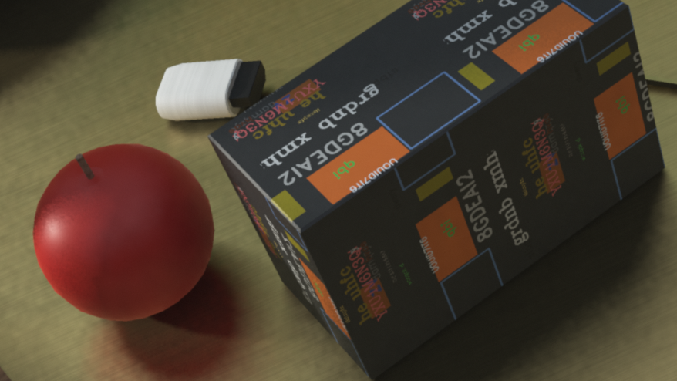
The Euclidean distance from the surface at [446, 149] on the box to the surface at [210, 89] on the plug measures 16.9 centimetres.
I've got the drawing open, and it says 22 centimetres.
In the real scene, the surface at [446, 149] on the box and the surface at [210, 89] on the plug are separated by 22 centimetres, point to point.
